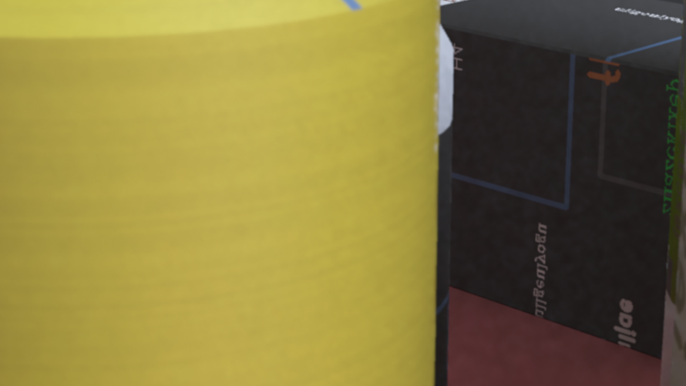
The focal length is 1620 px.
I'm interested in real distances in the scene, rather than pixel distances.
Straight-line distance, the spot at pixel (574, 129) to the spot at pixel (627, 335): 5.4 cm.
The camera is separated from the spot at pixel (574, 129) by 41 cm.
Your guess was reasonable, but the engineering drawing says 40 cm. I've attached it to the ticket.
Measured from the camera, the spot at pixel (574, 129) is 40 cm away.
